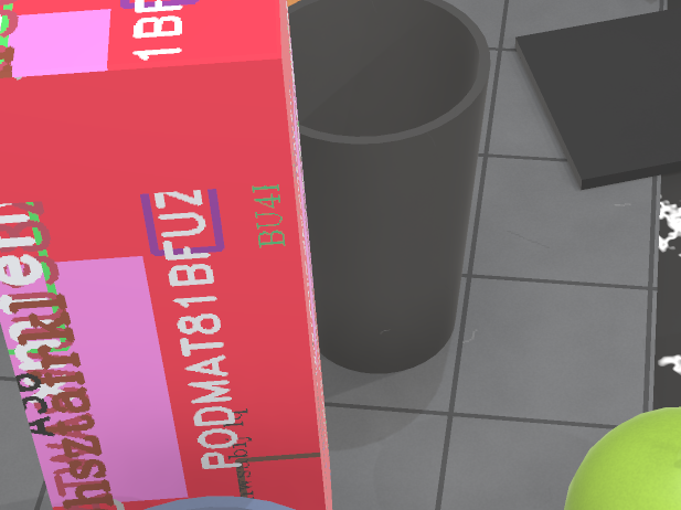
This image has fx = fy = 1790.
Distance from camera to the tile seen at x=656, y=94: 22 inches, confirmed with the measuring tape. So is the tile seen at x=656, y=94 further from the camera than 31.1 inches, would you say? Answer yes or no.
No
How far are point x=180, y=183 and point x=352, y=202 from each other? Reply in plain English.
5 inches
